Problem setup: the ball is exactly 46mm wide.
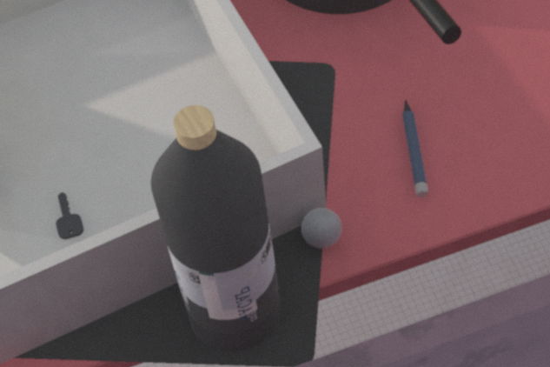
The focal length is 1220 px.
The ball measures 46mm across.
